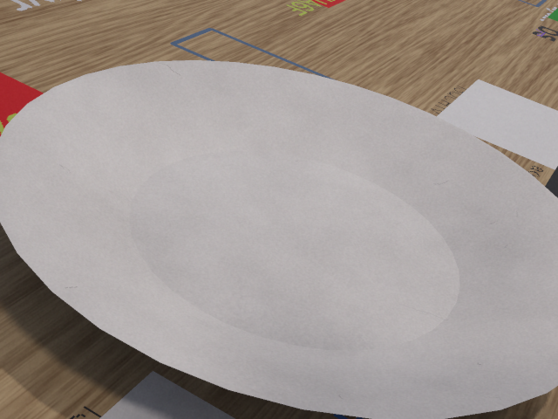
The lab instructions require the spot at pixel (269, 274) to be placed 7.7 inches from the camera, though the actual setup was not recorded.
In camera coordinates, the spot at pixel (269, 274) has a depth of 9.9 inches.
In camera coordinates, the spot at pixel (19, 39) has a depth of 14.2 inches.
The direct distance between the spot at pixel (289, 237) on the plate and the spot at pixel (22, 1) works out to 8 inches.
